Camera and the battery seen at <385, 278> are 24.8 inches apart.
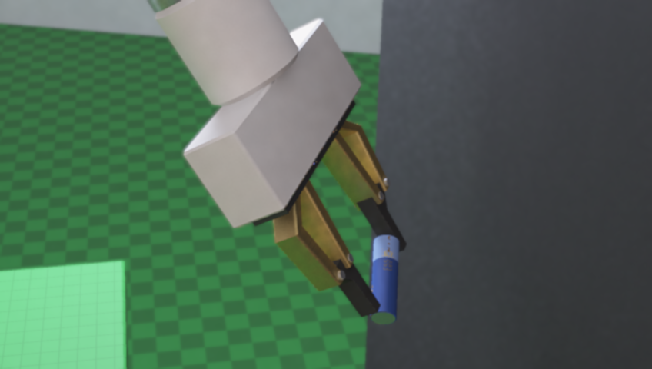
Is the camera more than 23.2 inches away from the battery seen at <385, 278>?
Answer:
Yep.
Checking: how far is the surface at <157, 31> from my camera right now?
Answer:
About 144.3 inches.
